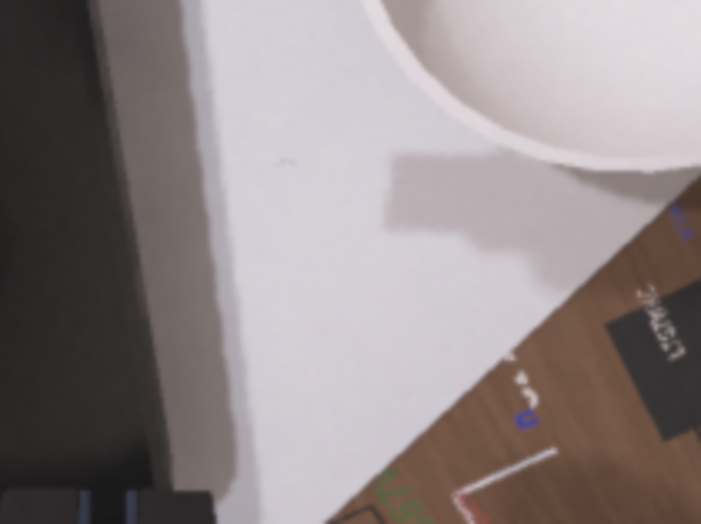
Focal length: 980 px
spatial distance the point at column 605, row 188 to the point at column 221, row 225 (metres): 0.092
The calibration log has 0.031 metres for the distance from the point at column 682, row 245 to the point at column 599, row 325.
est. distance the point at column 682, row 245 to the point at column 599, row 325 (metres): 0.031
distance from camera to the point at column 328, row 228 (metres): 0.261
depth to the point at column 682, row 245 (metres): 0.287
